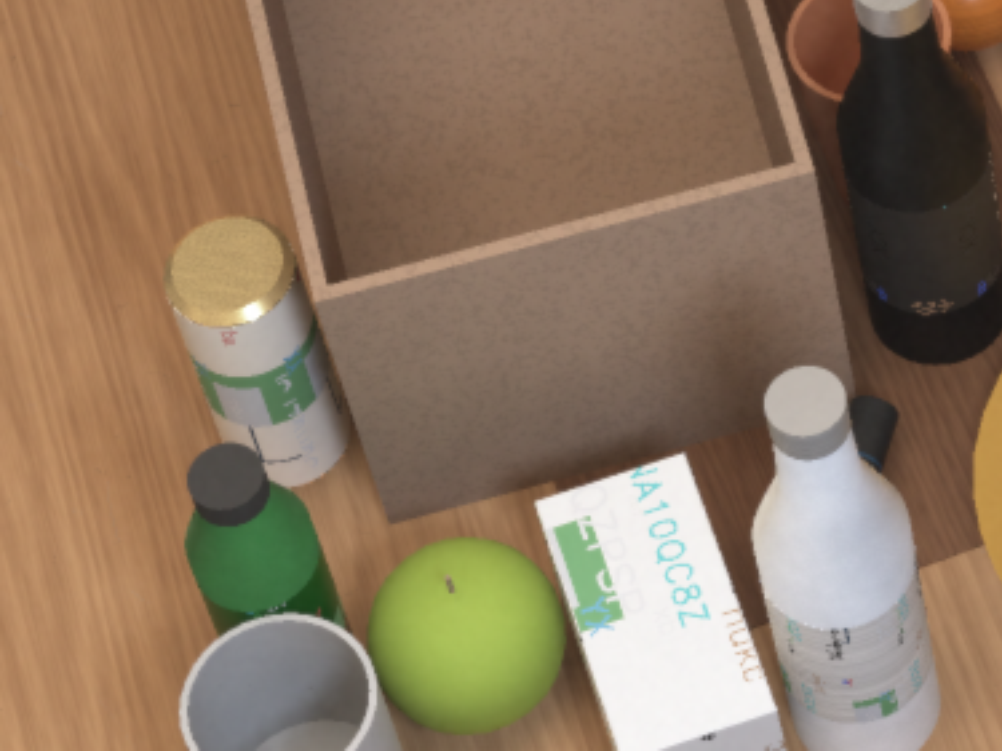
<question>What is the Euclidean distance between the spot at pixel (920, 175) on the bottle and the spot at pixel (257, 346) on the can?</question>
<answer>about 27 centimetres</answer>
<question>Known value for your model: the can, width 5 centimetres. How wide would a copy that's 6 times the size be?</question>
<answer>30 centimetres</answer>
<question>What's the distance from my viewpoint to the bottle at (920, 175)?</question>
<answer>about 201 centimetres</answer>
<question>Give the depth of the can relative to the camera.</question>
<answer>about 203 centimetres</answer>
